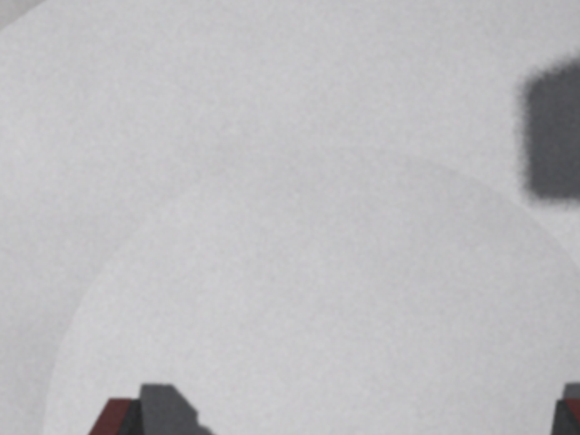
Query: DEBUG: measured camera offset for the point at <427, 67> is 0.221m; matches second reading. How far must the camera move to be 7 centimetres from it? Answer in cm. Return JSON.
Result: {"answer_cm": 15.1}
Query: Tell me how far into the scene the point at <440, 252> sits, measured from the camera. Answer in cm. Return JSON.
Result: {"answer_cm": 22}
